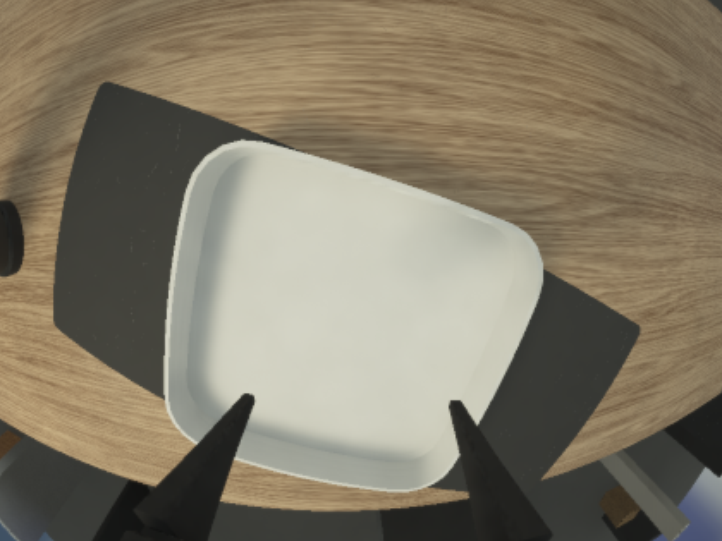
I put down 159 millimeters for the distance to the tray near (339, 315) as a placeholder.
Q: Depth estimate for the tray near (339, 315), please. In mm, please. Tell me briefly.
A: Looks like 247 millimeters.
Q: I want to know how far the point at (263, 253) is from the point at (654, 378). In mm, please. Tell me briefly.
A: My estimate is 500 millimeters.
